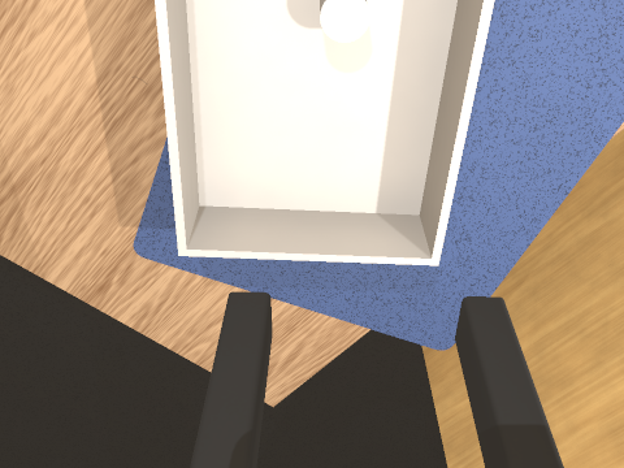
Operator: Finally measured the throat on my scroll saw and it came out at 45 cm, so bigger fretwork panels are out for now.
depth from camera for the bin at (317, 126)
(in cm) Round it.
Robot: 42 cm
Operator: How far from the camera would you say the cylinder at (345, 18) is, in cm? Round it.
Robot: 35 cm
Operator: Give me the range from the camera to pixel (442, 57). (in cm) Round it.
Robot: 39 cm
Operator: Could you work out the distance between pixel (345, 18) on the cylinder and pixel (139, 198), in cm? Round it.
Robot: 21 cm
